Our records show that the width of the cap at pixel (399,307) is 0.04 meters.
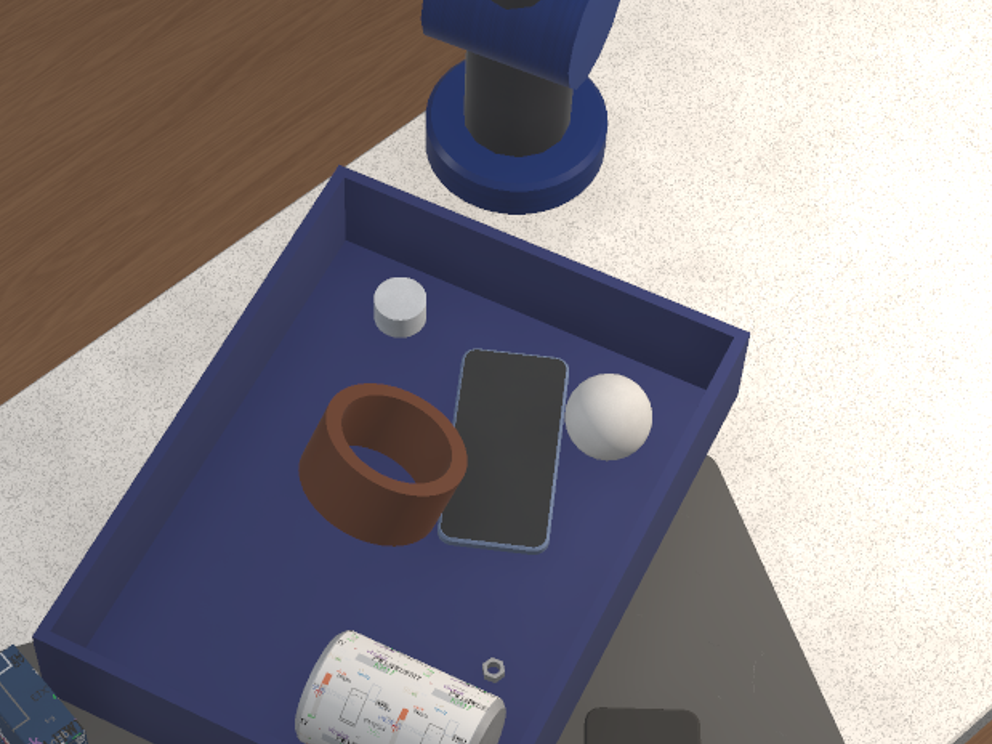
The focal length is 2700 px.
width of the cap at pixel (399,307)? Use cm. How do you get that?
Real size = 4.0 cm, as given
No estimate is needed, so the answer is 4.0 cm.
